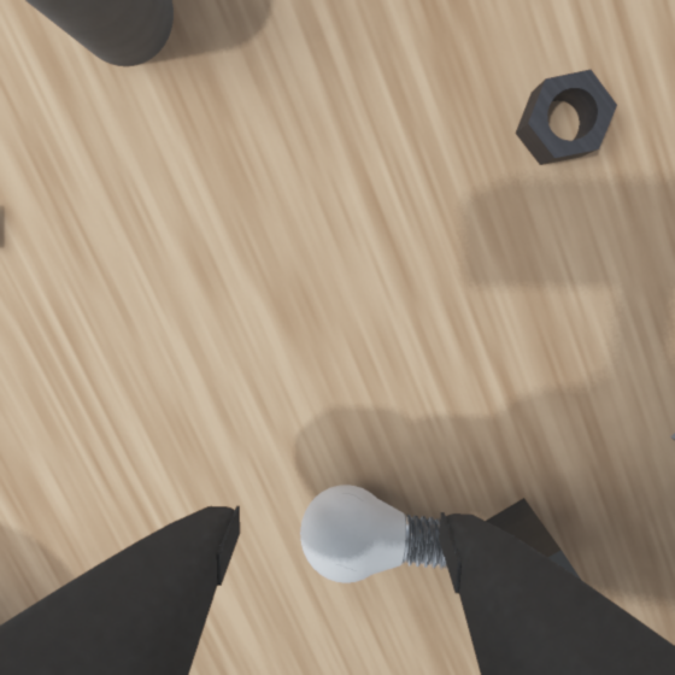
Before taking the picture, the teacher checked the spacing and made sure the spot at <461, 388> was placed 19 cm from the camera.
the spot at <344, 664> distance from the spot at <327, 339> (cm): 14
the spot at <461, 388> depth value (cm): 19
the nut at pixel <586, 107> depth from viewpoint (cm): 17
